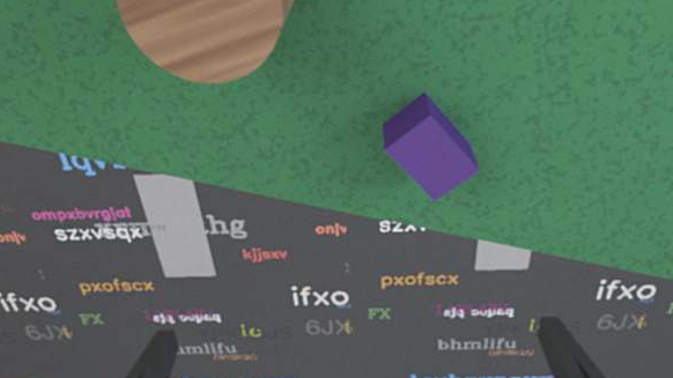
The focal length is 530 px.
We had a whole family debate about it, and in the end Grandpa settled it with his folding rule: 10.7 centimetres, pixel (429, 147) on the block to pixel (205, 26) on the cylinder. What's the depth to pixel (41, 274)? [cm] roughly 31.9 centimetres
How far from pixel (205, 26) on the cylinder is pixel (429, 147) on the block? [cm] 10.7 centimetres
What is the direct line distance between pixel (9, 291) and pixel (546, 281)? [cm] roughly 32.3 centimetres
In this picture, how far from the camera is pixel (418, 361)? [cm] roughly 35 centimetres
